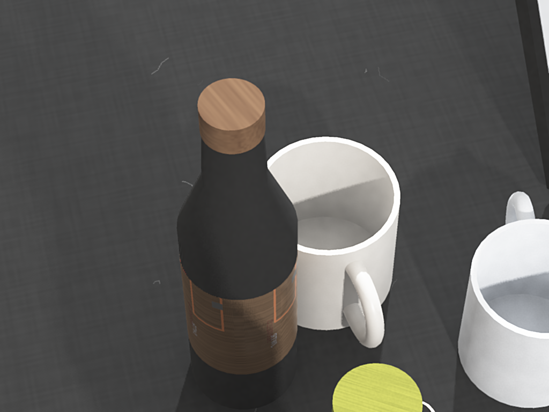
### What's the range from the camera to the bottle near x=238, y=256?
71.9 cm

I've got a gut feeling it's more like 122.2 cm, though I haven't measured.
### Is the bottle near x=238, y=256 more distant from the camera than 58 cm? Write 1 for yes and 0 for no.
1

